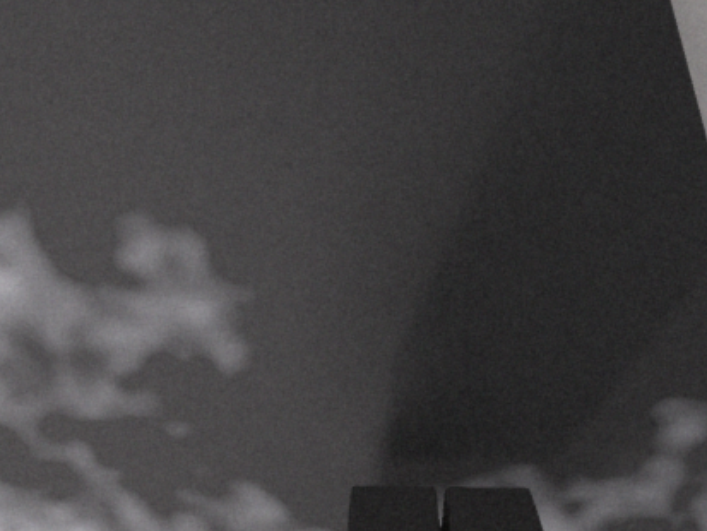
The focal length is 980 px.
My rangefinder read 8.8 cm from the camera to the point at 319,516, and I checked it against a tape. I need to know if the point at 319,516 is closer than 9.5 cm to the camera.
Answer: Yes
